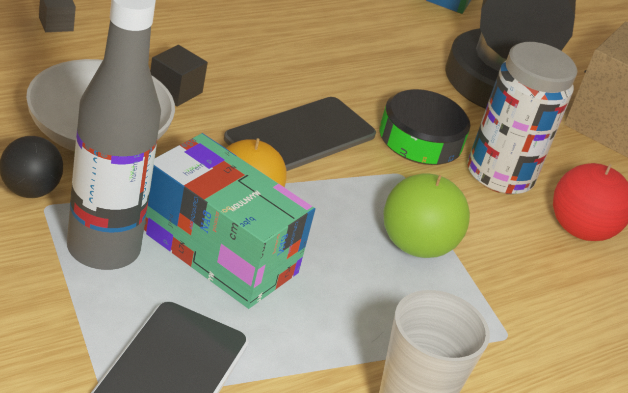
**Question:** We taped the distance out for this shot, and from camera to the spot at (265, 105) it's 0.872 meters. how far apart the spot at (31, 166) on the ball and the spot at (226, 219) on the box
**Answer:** 0.13 meters

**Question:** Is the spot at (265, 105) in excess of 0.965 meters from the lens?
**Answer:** nope

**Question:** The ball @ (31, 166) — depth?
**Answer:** 0.714 meters

